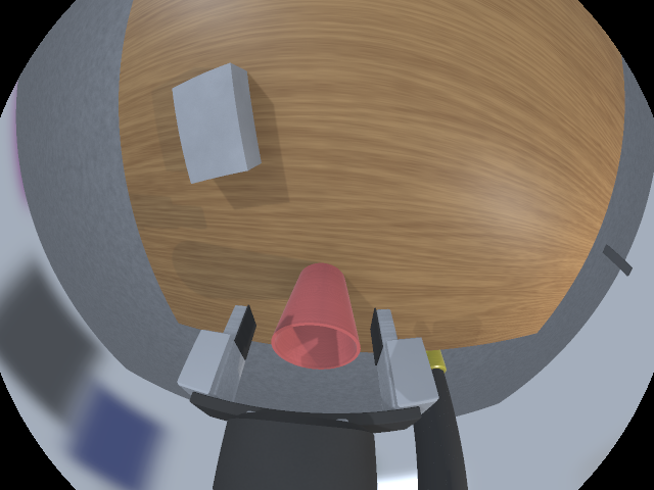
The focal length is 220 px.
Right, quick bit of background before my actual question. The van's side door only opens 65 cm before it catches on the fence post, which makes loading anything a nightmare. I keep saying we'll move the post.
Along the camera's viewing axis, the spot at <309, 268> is 23 cm out.
